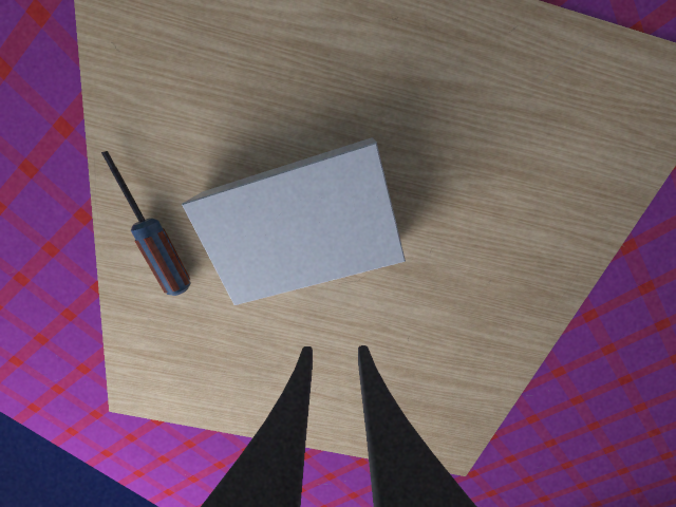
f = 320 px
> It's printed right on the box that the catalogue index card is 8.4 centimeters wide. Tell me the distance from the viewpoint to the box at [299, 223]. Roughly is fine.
Its depth is about 19 centimeters.
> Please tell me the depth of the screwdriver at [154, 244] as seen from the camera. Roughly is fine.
It's about 22 centimeters away.
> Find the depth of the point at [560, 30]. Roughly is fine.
The camera is 18 centimeters from the point at [560, 30].
